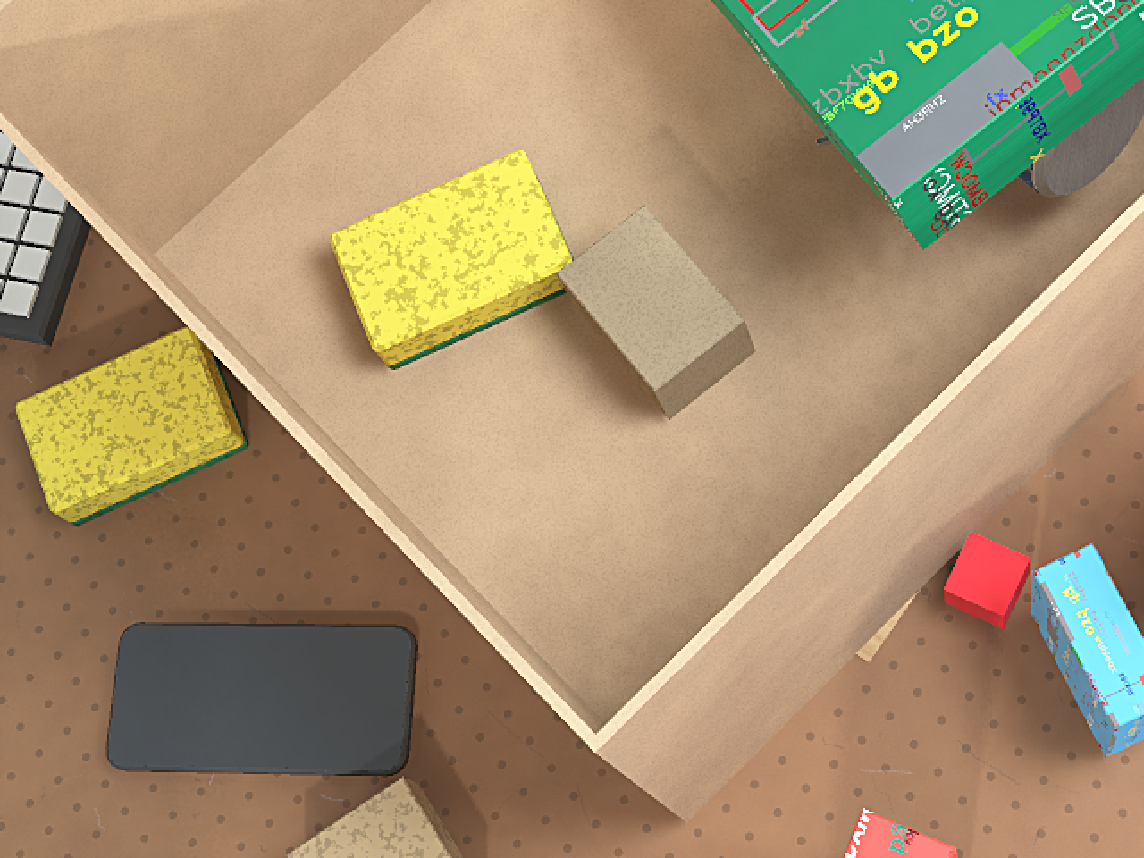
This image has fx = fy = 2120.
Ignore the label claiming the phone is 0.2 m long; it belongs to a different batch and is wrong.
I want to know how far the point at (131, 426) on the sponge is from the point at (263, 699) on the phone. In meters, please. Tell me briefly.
0.15 m or so.

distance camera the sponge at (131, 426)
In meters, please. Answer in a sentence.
I'd estimate 1.01 m.

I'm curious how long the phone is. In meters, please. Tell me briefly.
Around 0.14 m long.

